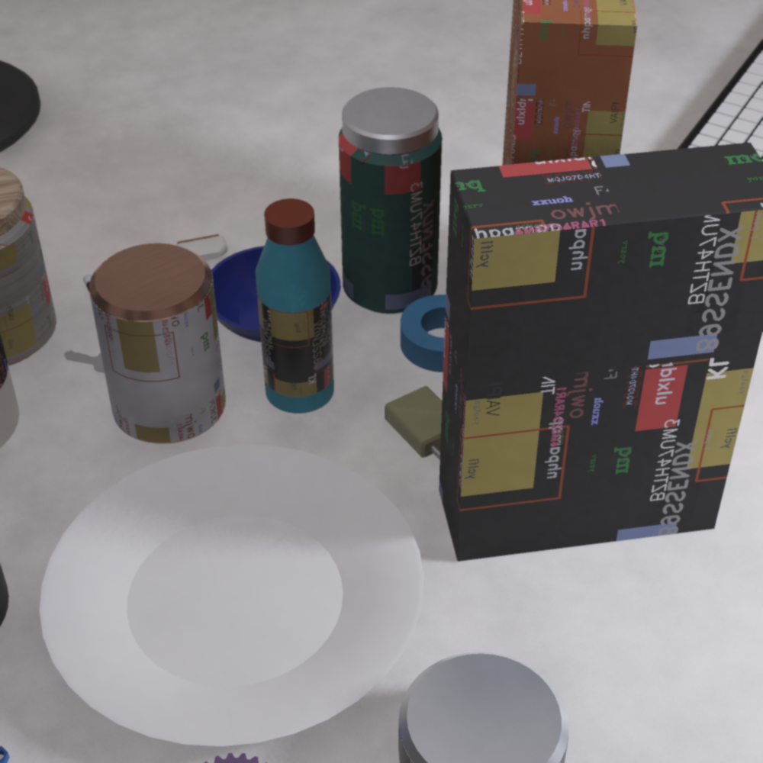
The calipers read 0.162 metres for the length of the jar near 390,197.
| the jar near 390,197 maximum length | 0.162 metres |
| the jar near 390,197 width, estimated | 0.069 metres |
